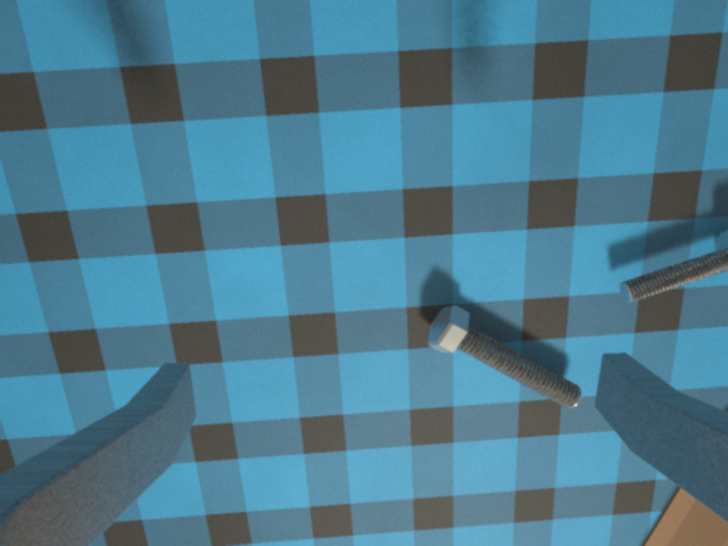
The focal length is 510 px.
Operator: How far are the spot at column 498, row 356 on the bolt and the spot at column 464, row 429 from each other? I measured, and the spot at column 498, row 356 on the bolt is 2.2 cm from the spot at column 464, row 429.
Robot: 2.2 cm
